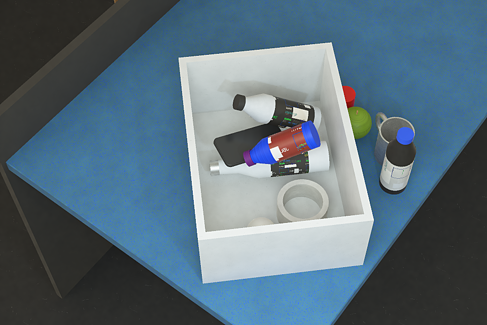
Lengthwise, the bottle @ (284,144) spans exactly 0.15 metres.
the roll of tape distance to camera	1.7 metres
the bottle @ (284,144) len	0.15 metres
